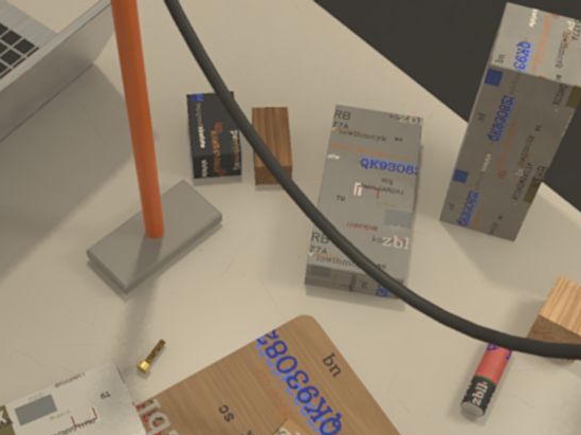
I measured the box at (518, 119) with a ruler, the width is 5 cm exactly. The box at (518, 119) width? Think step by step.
Physical span ≈ 5.0 cm (as stated)
There's nothing to calculate: the width is 5.0 cm.
